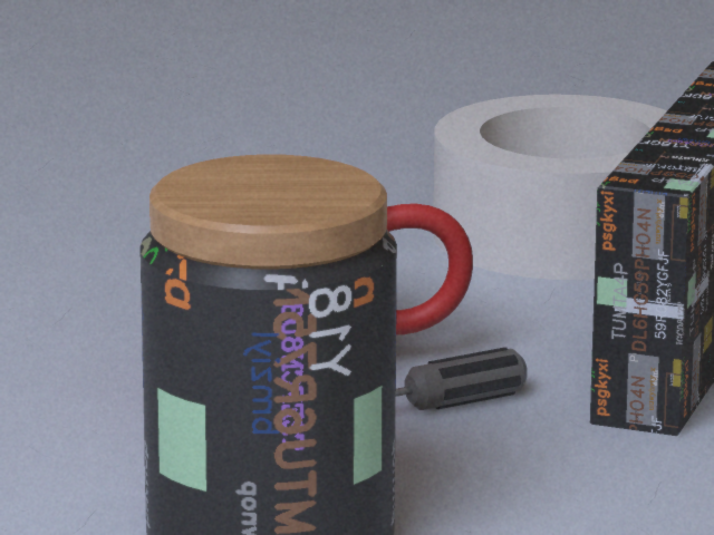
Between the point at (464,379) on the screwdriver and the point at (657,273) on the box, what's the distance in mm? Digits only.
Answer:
90
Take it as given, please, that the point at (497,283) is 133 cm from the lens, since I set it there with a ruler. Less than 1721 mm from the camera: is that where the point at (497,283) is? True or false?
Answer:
true
